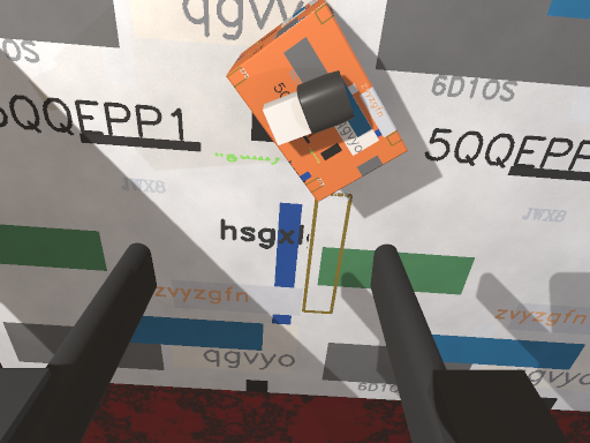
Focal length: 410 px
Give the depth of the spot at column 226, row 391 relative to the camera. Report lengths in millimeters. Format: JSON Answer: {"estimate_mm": 1648}
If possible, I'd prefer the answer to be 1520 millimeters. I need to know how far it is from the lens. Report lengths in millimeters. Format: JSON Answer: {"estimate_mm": 1648}
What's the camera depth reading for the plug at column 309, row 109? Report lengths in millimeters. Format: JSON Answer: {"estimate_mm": 173}
